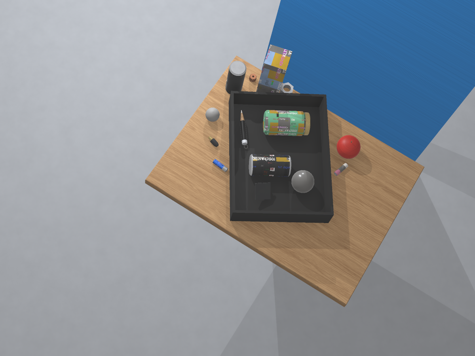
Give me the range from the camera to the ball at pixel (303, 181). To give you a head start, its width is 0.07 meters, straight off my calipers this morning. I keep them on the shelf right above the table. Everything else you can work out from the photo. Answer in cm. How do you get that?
True size ≈ 7.0 cm (given)
Edge pixels: (291, 181), (314, 181)
Apparent size = 314 - 291 = 23 px
Focal length ≈ 800 px
Depth = focal length * true size / apparent size = 800 * 7.0 / 23 = 243.5 cm
